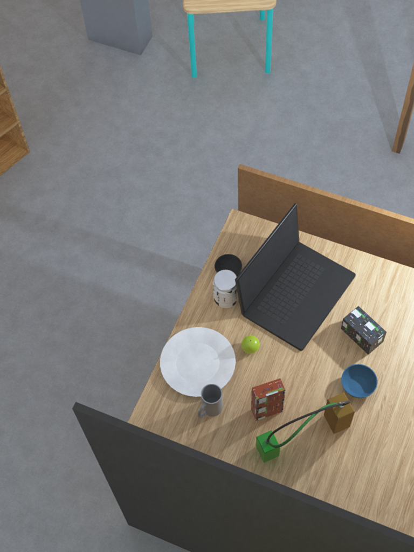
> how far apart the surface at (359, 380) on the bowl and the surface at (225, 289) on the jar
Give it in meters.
0.5
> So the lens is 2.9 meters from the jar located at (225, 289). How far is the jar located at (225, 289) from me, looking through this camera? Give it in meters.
2.9
